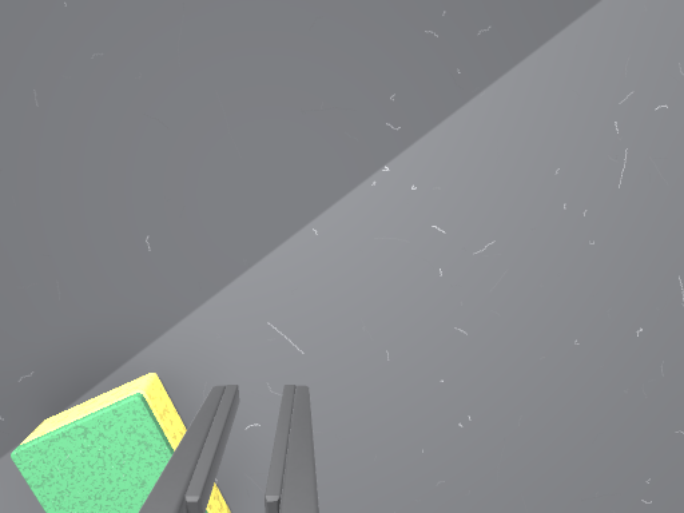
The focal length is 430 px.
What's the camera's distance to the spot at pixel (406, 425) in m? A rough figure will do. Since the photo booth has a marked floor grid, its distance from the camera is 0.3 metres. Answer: 0.3 metres.
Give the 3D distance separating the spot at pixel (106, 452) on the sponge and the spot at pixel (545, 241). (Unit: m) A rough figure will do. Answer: ~0.3 metres.
